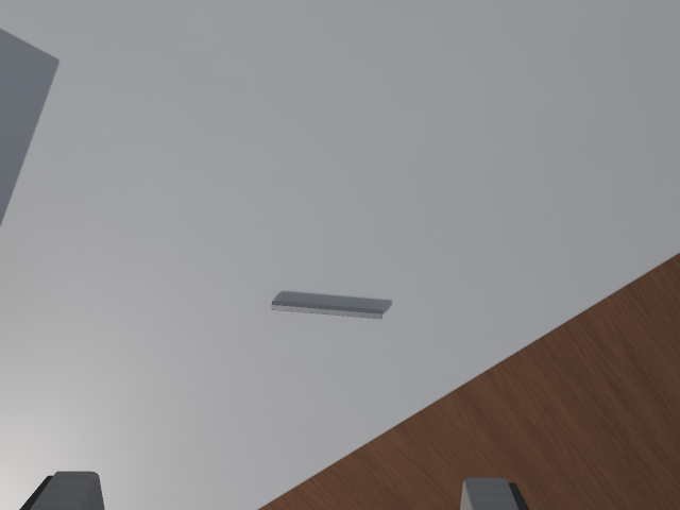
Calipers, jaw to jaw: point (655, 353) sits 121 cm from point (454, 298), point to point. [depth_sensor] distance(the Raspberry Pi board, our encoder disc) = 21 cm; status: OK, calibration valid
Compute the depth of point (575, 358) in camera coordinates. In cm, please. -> About 121.7cm.
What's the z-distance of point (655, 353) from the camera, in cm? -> About 121.6cm.
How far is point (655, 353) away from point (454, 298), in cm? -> 121cm.
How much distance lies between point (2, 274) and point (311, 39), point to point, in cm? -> About 15.7cm.
